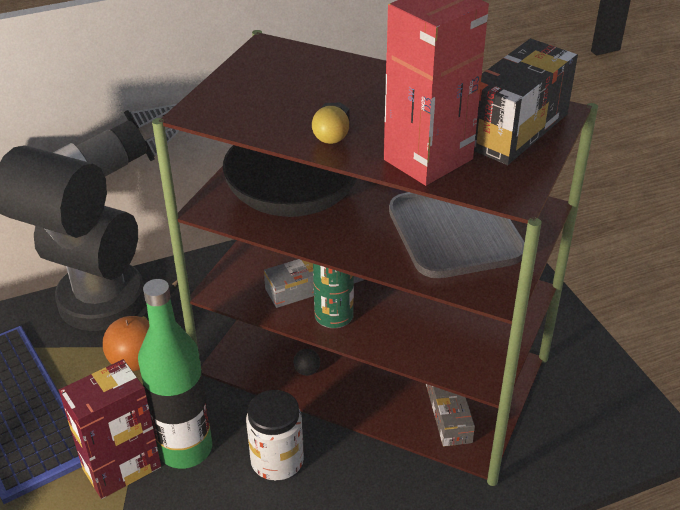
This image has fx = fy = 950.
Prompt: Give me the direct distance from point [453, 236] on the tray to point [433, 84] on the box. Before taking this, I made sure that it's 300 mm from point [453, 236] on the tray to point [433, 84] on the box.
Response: 300 mm

